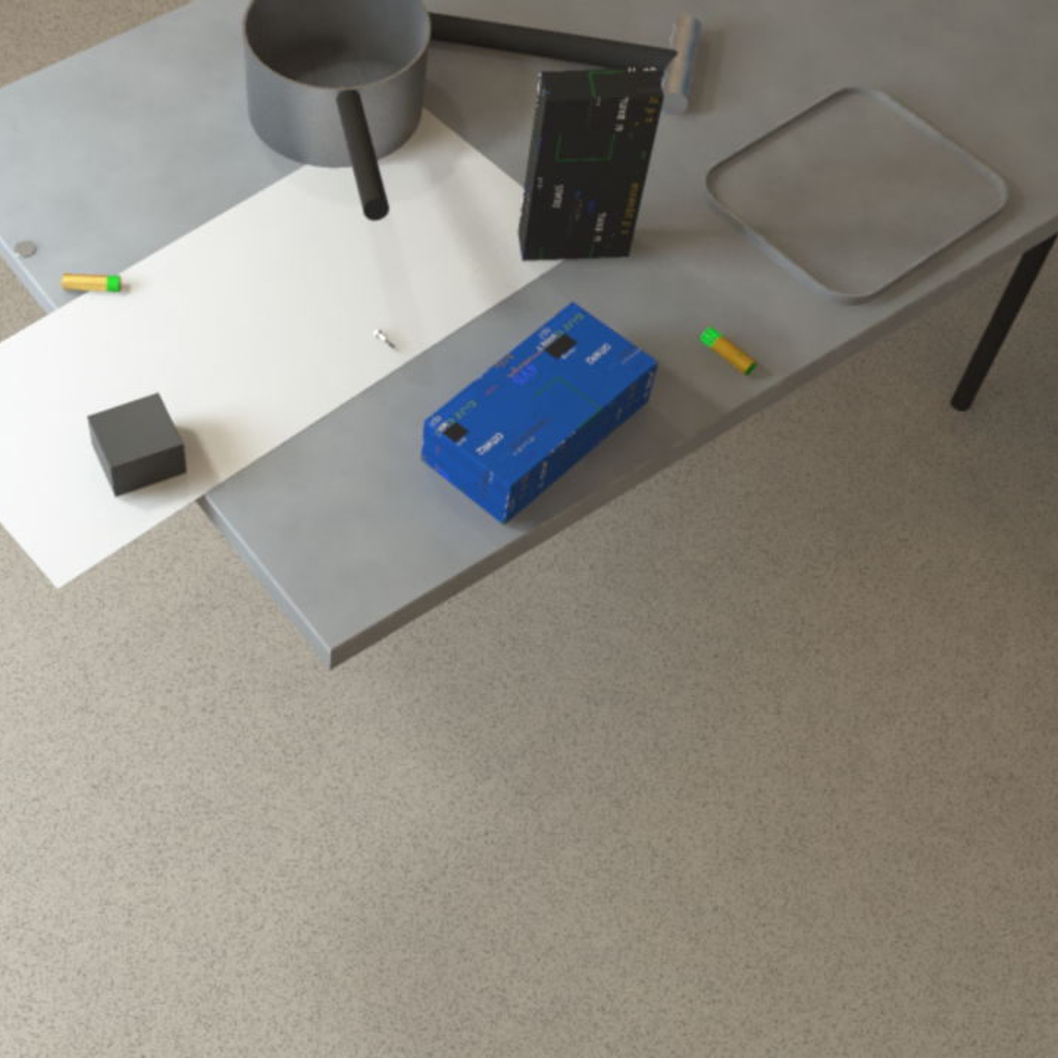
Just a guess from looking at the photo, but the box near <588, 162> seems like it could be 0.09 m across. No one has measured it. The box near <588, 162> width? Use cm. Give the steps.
Depth ≈ 142.6 cm
Edges: (530, 156), (646, 172)
Apparent size = √((646 − 530)² + (172 − 156)²) = 117 px
Focal length ≈ 1730 px
True size = depth × apparent size ÷ focal length = 142.6 × 117 ÷ 1730 = 9.6 cm
